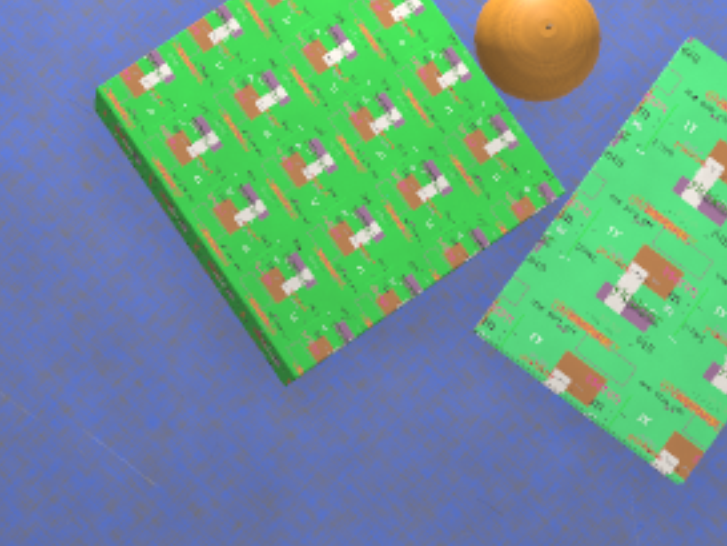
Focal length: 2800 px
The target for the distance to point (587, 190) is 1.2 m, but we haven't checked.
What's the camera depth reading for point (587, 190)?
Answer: 1.87 m or so.
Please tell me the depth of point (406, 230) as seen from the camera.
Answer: Roughly 1.79 m from the viewpoint.
